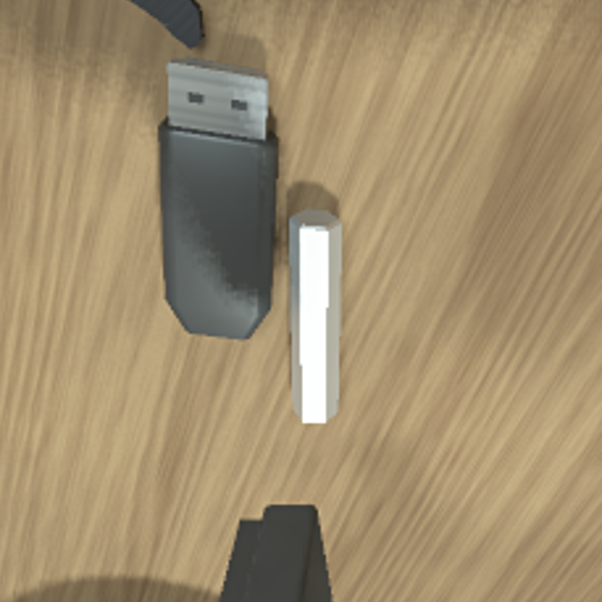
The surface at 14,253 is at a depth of 162 mm.
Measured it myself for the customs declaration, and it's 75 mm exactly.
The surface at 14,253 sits 75 mm from the camera.
